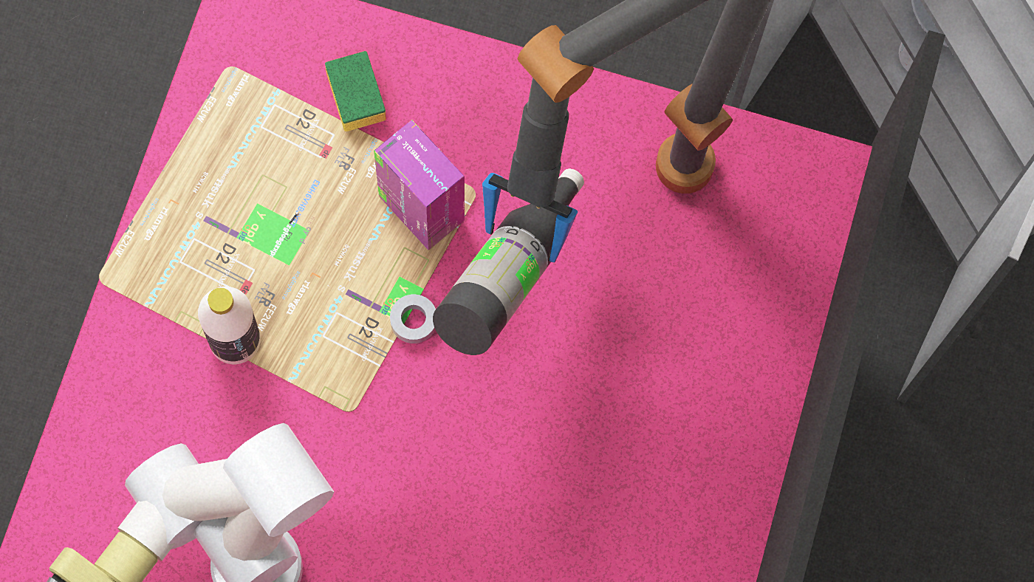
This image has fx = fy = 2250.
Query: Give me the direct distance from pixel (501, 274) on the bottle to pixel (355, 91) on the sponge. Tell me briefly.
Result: About 0.45m apart.
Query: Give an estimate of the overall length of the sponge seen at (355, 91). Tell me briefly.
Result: Around 0.1m long.
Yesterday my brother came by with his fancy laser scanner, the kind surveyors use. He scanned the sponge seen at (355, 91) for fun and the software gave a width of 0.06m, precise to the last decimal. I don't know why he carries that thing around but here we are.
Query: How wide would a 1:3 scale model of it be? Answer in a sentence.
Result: Going by the figure you gave, it's 0.02m.
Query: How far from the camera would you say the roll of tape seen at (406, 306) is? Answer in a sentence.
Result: It's 2.93m away.
